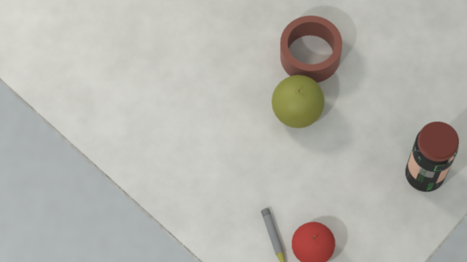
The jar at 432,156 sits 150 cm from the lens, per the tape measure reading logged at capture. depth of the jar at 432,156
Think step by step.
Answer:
Depth ≈ 150.0 cm (your figure)
There's nothing to calculate: the depth is 150.0 cm.
